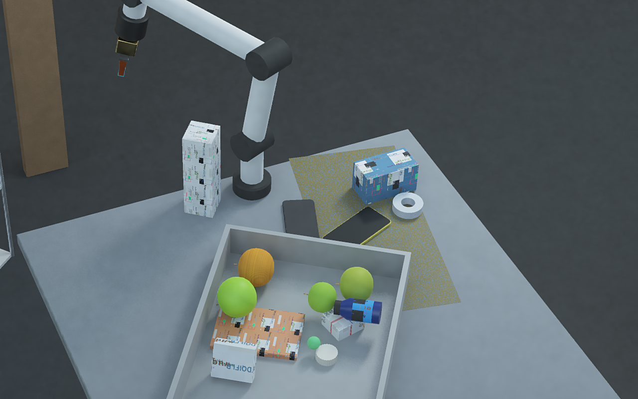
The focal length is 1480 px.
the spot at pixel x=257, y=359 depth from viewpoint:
3 m
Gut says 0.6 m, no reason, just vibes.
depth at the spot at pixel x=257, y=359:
3 m
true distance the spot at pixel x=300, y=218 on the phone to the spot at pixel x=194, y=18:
0.5 m
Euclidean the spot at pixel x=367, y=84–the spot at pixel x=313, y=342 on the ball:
2.2 m
